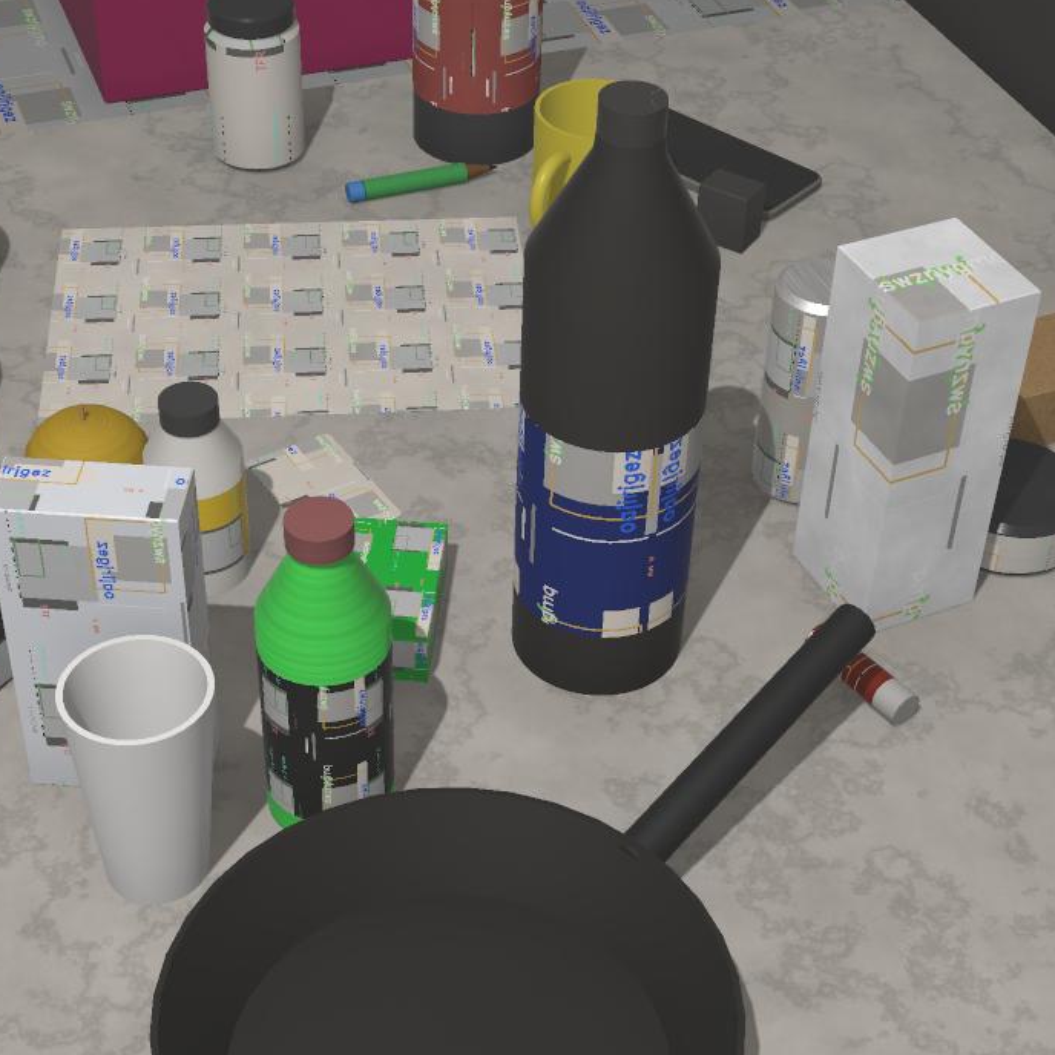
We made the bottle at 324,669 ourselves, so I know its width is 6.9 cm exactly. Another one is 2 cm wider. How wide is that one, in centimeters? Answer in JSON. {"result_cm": 8.9}
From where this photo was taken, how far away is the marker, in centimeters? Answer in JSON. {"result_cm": 167.1}
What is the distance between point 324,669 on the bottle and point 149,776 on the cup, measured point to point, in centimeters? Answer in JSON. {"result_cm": 10.3}
